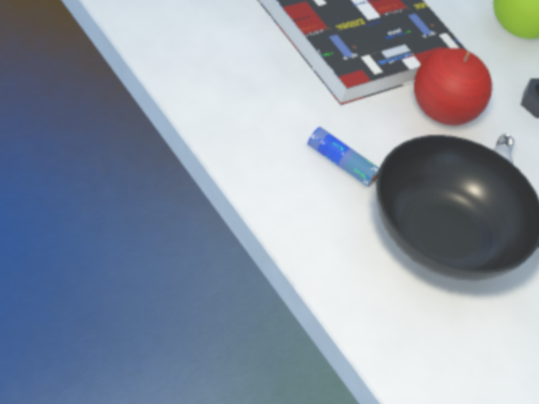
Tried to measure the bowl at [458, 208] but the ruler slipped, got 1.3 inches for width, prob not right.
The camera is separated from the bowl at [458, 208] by 45.5 inches.
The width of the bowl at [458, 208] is 6.1 inches.
